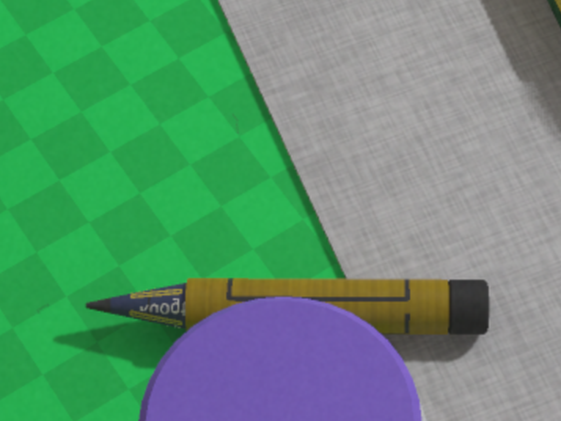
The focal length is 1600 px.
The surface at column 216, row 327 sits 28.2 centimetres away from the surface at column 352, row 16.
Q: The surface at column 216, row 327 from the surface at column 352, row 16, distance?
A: 28.2 centimetres
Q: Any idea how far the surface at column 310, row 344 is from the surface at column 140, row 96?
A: 26.5 centimetres
